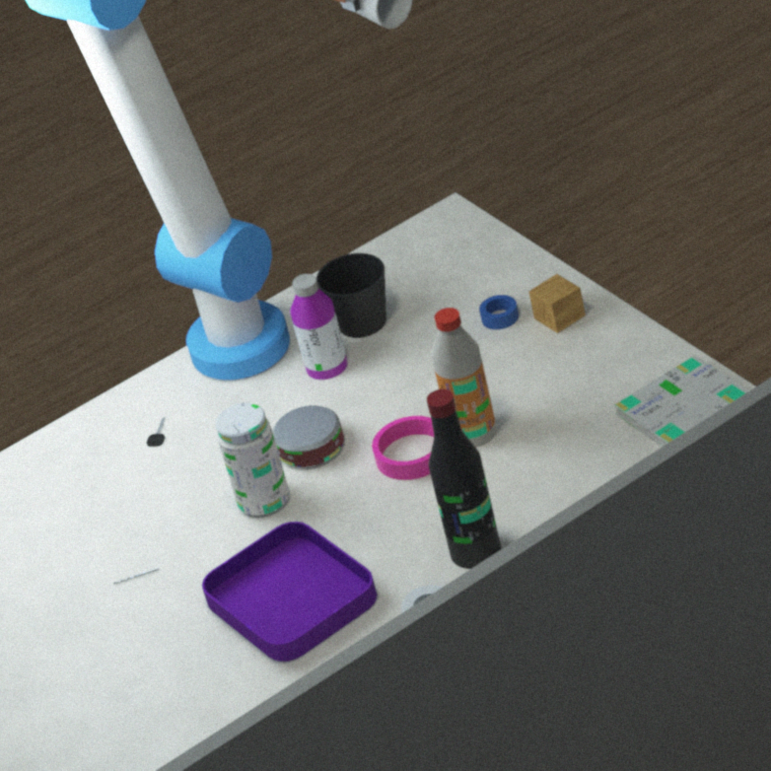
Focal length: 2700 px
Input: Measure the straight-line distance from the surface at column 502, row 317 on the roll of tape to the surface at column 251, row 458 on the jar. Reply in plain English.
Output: About 0.42m apart.
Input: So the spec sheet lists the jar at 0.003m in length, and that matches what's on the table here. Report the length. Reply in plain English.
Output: About 0.14m, going by the photo. Is 0.003m a typo?
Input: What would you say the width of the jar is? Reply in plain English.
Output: Somewhere near 0.06m.
